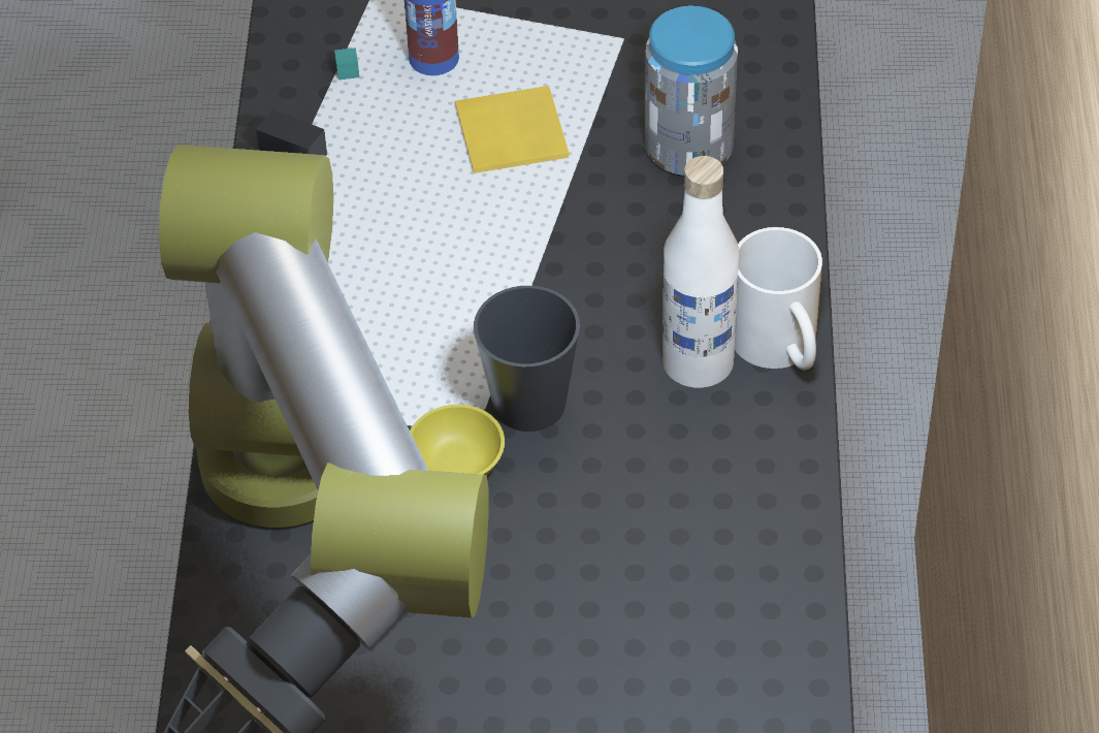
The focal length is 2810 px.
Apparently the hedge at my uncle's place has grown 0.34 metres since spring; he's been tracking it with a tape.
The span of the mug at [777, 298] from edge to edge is 0.07 metres.
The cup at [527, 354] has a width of 0.08 metres.
